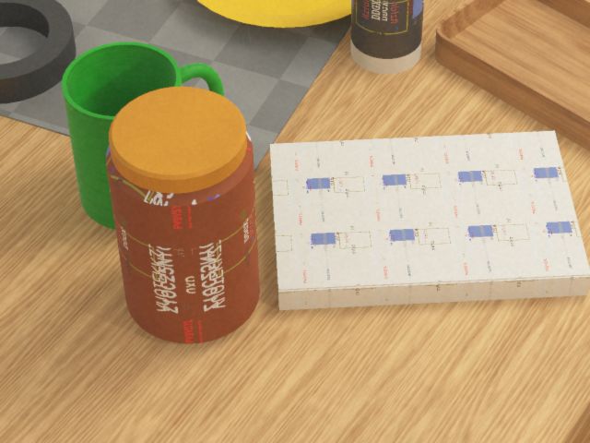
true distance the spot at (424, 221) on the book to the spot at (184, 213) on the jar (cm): 21
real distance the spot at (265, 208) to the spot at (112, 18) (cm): 25
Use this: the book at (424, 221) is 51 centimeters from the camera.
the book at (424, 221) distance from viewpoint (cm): 51
